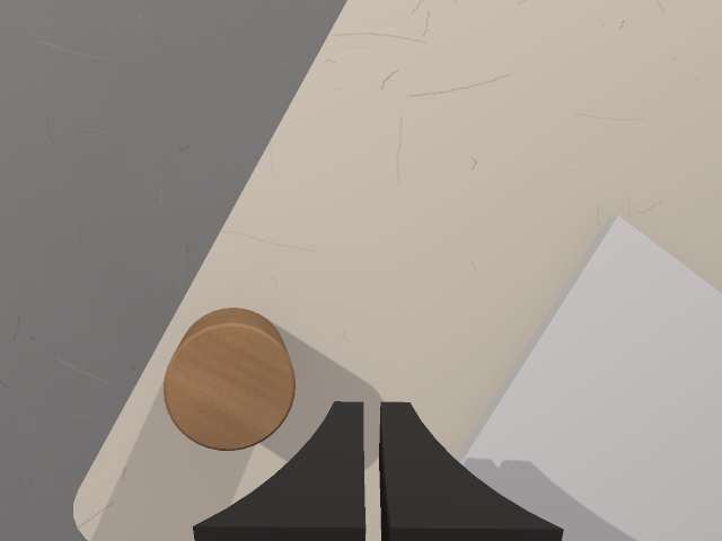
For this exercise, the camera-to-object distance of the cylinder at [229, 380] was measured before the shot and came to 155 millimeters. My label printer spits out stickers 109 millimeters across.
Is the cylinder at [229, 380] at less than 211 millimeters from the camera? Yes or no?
Yes.
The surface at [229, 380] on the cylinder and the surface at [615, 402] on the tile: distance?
~126 millimeters.
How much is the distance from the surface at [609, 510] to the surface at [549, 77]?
~140 millimeters.
